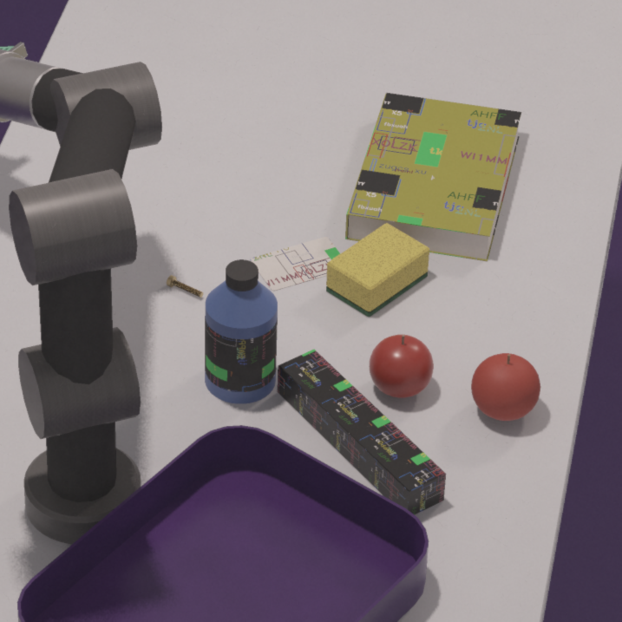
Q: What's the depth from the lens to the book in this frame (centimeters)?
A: 270
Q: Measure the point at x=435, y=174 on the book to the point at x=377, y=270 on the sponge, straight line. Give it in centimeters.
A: 17
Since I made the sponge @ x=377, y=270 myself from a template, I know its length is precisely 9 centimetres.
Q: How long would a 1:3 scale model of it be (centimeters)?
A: 3
